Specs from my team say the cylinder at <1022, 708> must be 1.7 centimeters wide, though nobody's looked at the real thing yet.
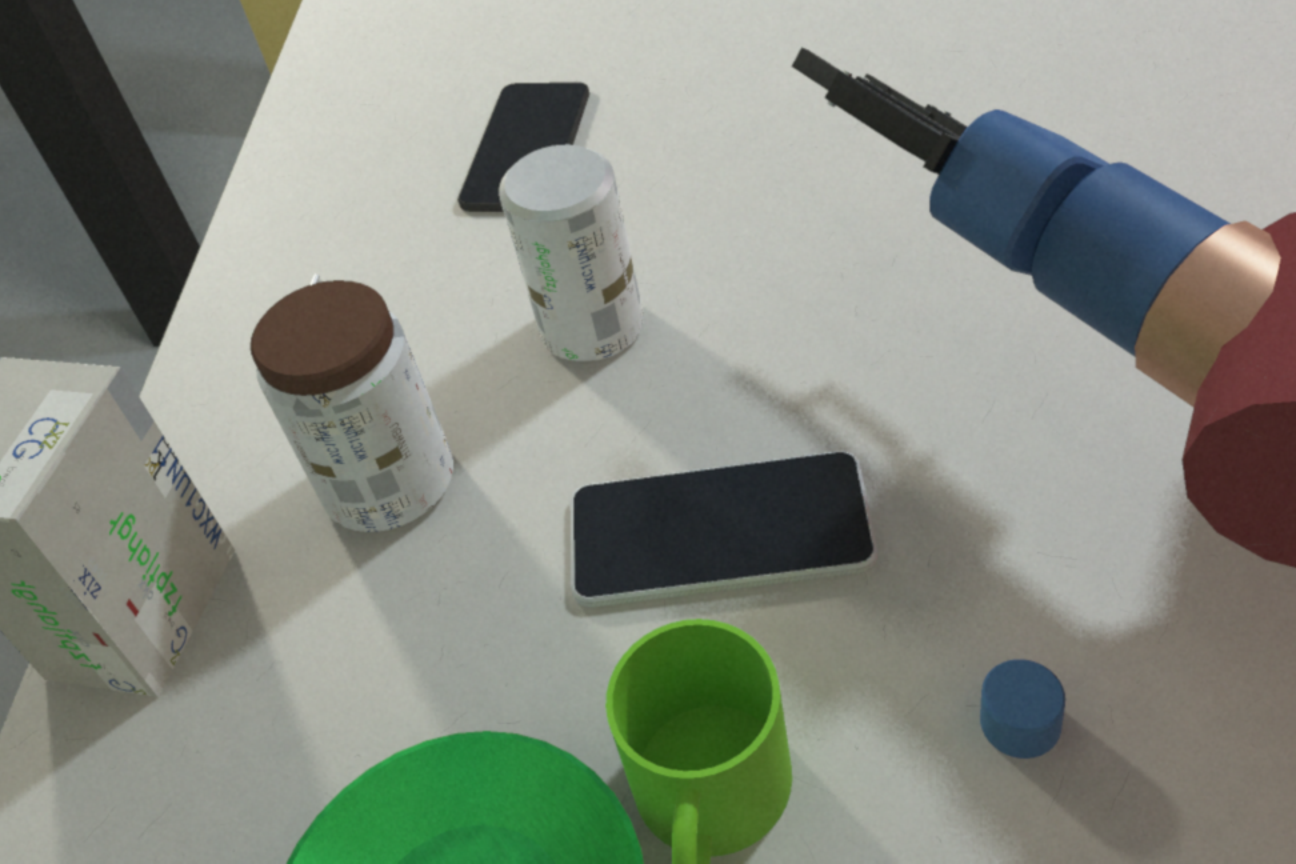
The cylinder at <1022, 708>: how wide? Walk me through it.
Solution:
Depth ≈ 60.0 cm
Opposite edges: (980, 708), (1064, 708)
Apparent span = 1064 - 980 = 84 px
Focal length ≈ 1340 px
Physical span = depth × apparent span / focal length = 60.0 × 84 / 1340 = 3.8 cm
